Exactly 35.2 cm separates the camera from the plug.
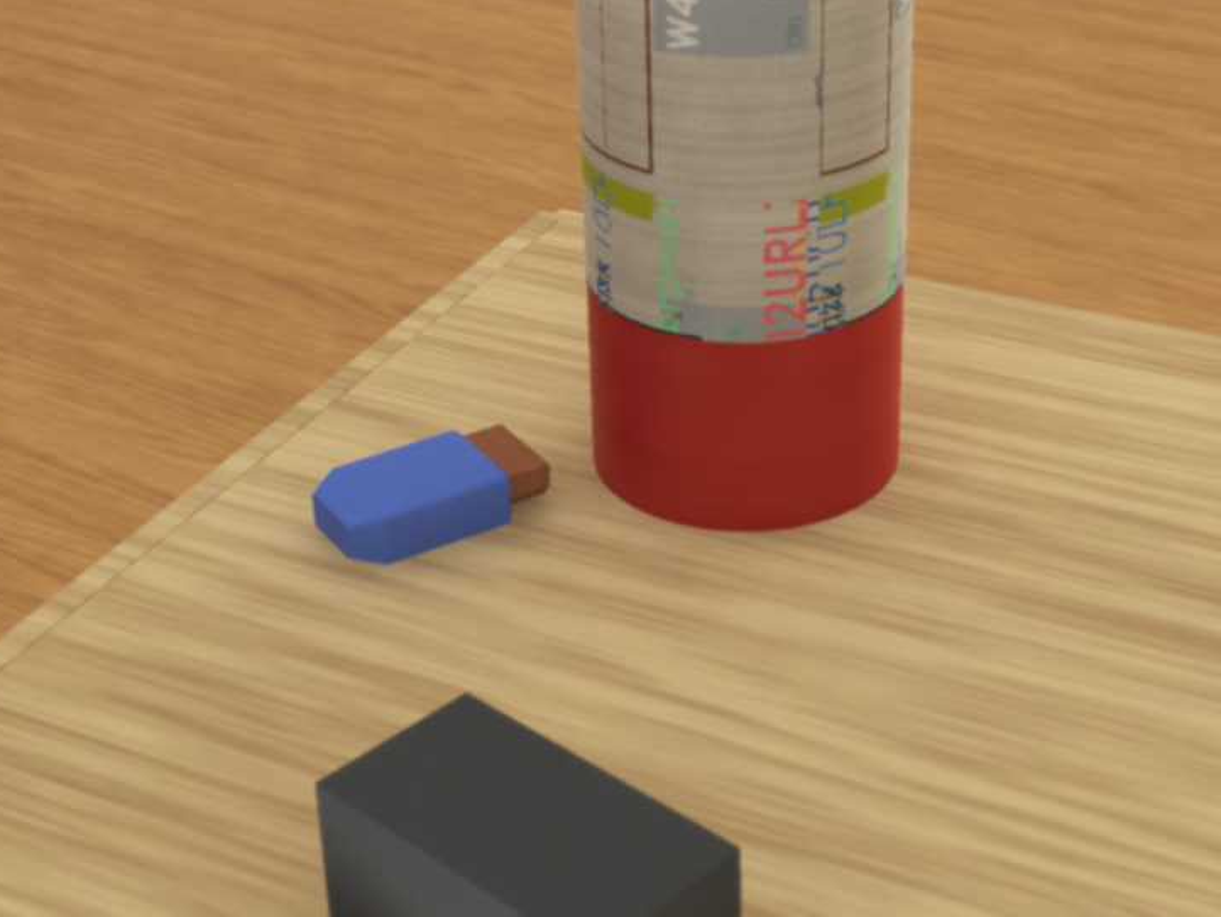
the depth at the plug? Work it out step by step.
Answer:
Depth = 35.2 cm (your figure)
So the depth is 35.2 cm.
